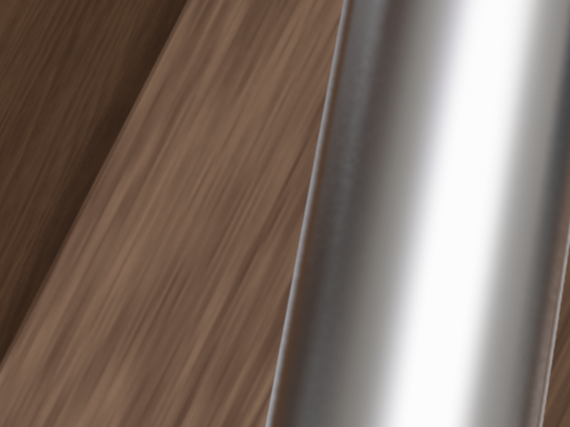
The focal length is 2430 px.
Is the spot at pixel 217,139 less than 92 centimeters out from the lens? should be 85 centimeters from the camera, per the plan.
no
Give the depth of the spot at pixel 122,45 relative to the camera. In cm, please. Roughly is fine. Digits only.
184
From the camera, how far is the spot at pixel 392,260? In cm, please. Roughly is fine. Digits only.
59
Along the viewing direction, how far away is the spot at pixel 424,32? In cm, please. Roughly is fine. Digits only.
61
